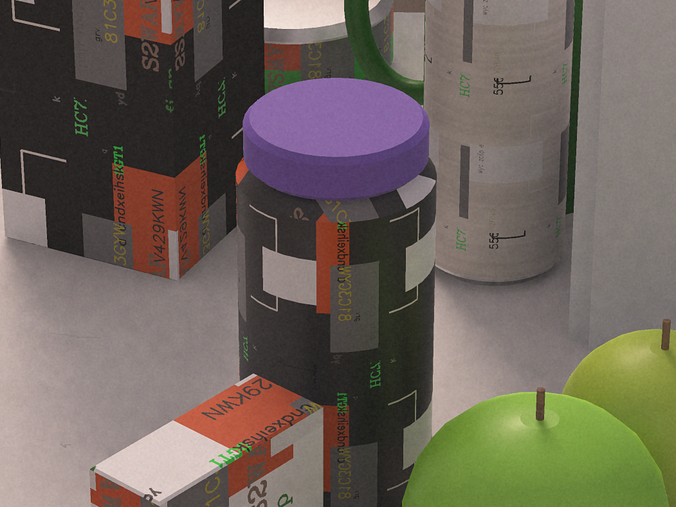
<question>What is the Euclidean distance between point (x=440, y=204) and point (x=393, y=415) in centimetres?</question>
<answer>17 cm</answer>
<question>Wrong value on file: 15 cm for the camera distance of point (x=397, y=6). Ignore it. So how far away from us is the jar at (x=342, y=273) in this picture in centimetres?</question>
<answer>92 cm</answer>
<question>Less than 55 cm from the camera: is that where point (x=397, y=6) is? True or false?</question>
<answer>false</answer>
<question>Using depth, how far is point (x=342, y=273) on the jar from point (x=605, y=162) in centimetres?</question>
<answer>15 cm</answer>
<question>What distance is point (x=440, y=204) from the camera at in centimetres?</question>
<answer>110 cm</answer>
